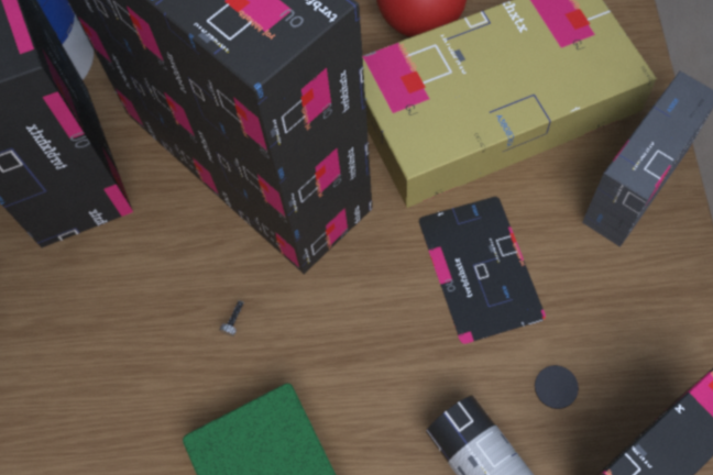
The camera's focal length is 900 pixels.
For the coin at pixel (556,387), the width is 25 mm.
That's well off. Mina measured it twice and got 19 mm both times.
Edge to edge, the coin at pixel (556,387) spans 19 mm.
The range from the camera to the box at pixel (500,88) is 429 mm.
